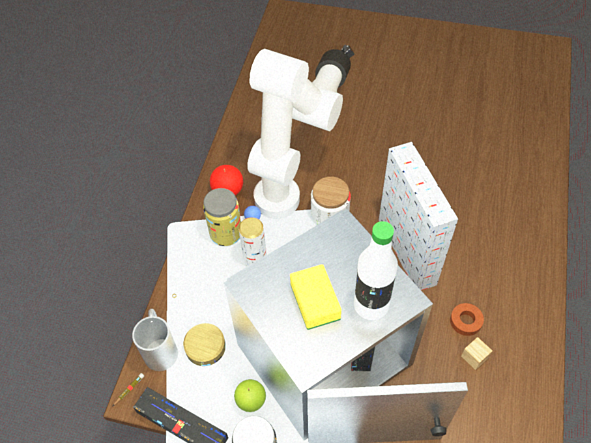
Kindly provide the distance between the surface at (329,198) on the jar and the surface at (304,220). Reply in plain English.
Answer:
In the real scene, the surface at (329,198) on the jar and the surface at (304,220) are separated by 110 millimetres, point to point.
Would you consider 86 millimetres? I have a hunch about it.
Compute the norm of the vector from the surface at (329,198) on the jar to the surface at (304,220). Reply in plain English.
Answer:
Straight-line distance, the surface at (329,198) on the jar to the surface at (304,220): 110 millimetres.
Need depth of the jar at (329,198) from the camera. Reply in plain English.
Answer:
The camera sees the jar at (329,198) at a depth of 1496 millimetres.
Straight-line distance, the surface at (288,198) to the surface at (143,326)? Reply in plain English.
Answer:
A straight line from the surface at (288,198) to the surface at (143,326) would be 452 millimetres long.
